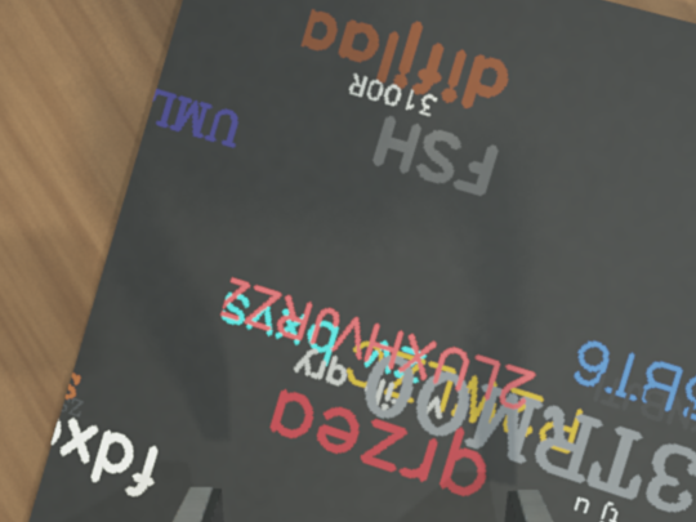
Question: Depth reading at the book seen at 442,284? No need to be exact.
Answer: 16 cm

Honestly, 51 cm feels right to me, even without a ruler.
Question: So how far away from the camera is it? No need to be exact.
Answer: 16 cm

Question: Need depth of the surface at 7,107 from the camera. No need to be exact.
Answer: 19 cm

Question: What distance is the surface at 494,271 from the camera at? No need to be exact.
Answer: 16 cm

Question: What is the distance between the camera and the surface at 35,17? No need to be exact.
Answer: 19 cm

